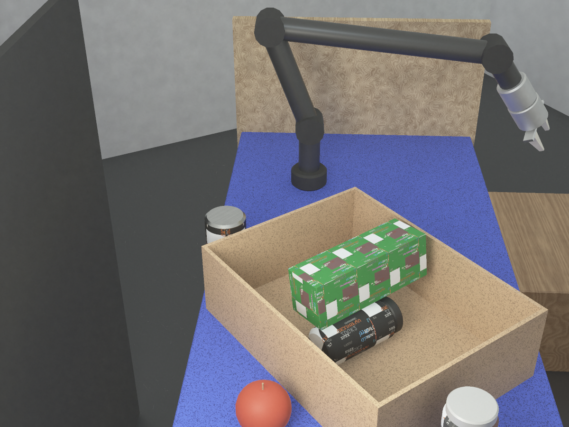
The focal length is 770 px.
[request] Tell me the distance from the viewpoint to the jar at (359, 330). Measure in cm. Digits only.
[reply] 109.2
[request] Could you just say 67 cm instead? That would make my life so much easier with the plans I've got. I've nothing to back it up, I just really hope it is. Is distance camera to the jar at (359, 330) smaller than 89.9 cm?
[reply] no
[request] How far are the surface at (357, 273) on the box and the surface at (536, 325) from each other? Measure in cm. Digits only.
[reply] 24.9
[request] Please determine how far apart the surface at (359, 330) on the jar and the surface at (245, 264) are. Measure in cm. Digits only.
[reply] 22.9
